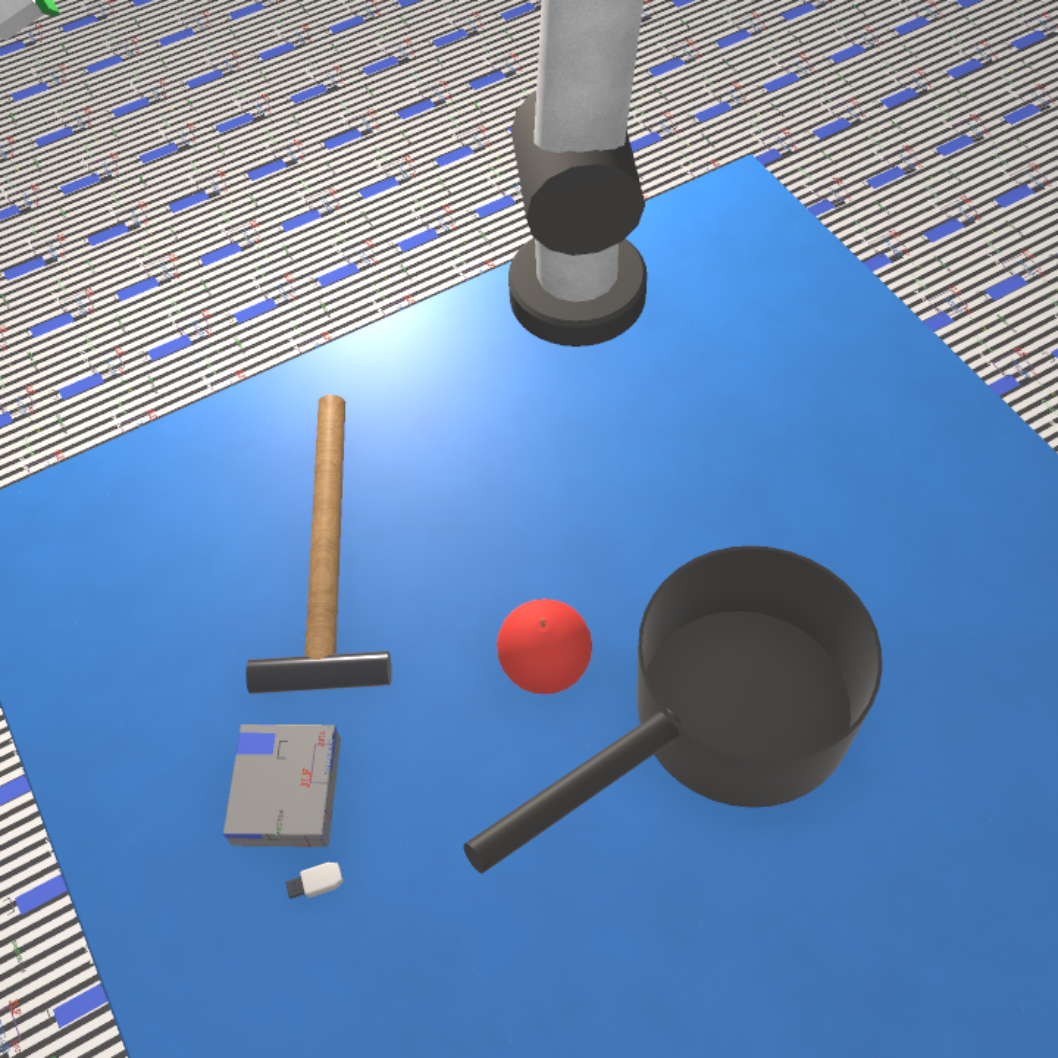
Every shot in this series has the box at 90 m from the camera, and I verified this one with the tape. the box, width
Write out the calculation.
90 m can't be right, so I'll go by the picture.
Depth ≈ 90.0 cm
Opposite edges: (232, 779), (334, 791)
Apparent span = √((334 - 232)² + (791 - 779)²) = 103 px
Focal length ≈ 1230 px
Physical span = depth × apparent span / focal length = 90.0 × 103 / 1230 = 7.5 cm
